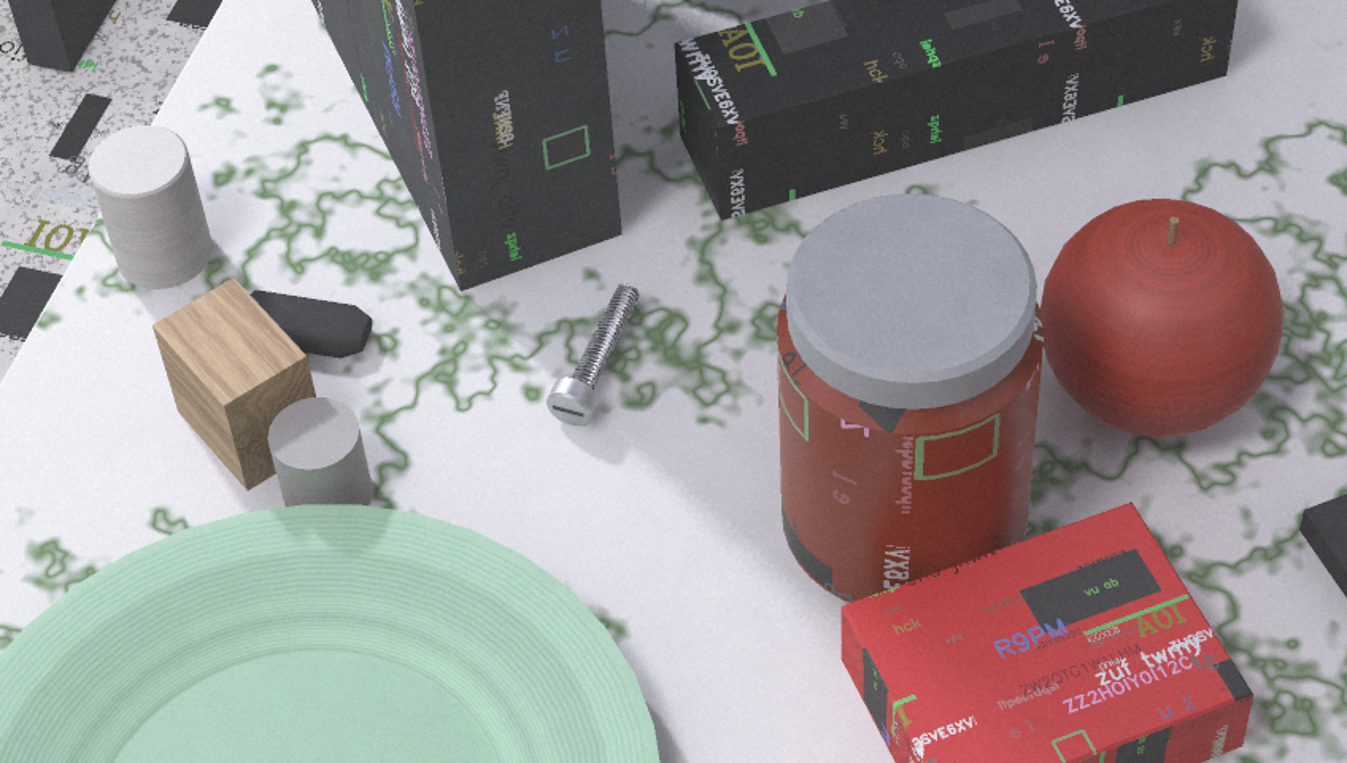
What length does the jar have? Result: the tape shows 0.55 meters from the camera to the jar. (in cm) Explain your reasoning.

Depth ≈ 55.0 cm, as given
Endpoints: (910, 194), (910, 580)
Apparent size = 580 - 194 = 386 px
Focal length ≈ 2760 px
Real size = depth × apparent size / focal length = 55.0 × 386 / 2760 = 7.7 cm
